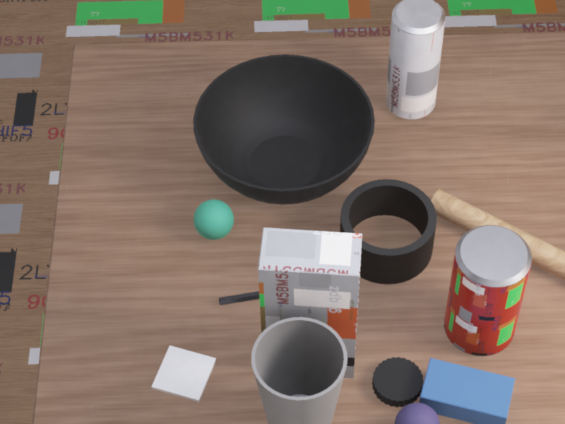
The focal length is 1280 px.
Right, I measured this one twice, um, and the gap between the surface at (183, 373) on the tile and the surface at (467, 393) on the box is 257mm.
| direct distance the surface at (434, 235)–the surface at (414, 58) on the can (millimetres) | 184 |
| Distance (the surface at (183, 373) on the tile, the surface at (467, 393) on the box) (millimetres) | 257 |
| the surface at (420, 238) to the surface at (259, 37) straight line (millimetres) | 1240 |
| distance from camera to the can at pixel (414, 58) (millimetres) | 1278 |
